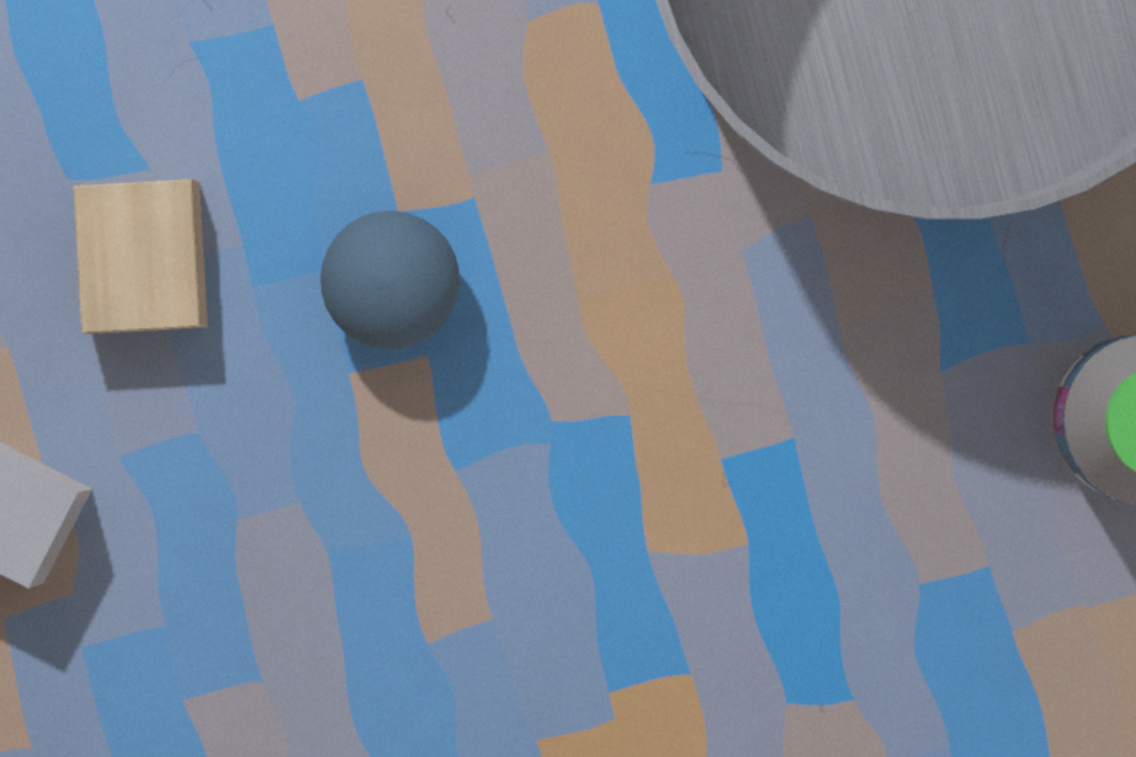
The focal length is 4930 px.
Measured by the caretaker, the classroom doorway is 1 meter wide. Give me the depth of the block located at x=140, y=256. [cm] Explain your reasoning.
Physical size ≈ 3.6 cm
Endpoints: (77, 260), (202, 253)
Size in pixels = sqrt((202 - 77)^2 + (260 - 253)^2) = 125 px
Distance = focal length * physical size / size in pixels = 4930 * 3.6 / 125 = 142.0 cm
